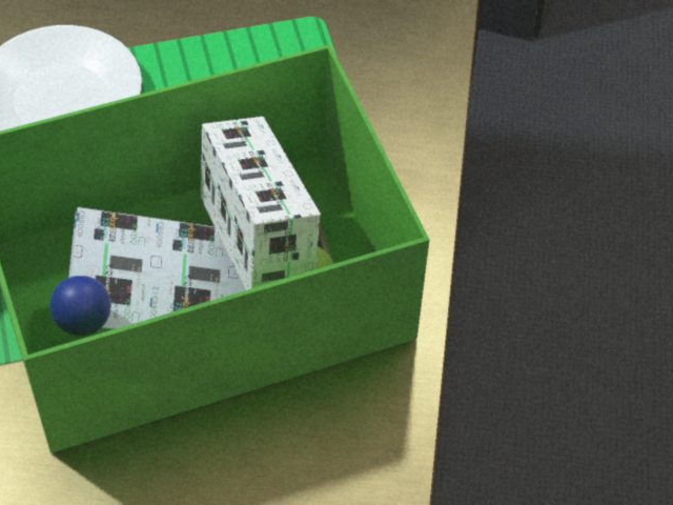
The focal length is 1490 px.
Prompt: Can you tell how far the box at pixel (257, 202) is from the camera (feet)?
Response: The box at pixel (257, 202) sits 4.5 feet from the camera.

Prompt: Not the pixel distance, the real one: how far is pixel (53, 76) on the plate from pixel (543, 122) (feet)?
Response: The Euclidean distance from pixel (53, 76) on the plate to pixel (543, 122) measures 4 feet.

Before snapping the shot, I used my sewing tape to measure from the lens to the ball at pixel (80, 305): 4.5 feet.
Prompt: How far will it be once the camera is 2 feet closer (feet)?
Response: Going by the figure you gave, it's 2.5 feet.

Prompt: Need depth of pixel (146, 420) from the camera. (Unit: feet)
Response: Pixel (146, 420) sits 4.7 feet from the camera.

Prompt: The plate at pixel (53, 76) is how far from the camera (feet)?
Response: The plate at pixel (53, 76) is at a depth of 5.6 feet.

